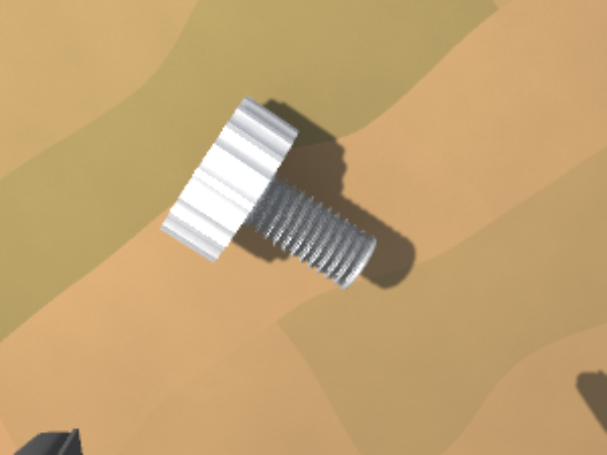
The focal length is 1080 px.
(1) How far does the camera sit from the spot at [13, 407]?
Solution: 0.401 metres
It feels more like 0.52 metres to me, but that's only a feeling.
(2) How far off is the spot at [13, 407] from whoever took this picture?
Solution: 0.401 metres
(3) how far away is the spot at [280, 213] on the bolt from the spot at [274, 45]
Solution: 0.054 metres
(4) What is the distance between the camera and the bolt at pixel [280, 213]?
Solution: 0.331 metres
